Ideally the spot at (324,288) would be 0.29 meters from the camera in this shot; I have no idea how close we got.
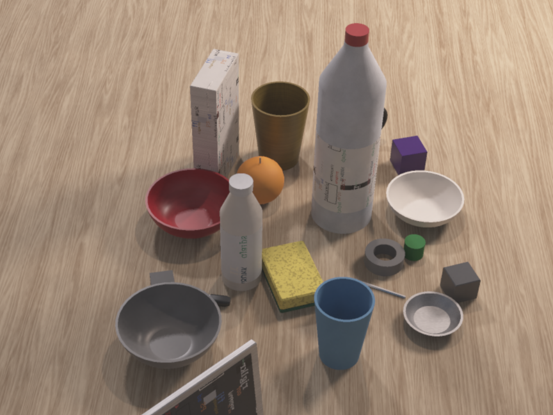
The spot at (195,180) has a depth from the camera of 1.48 meters.
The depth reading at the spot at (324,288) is 1.23 meters.
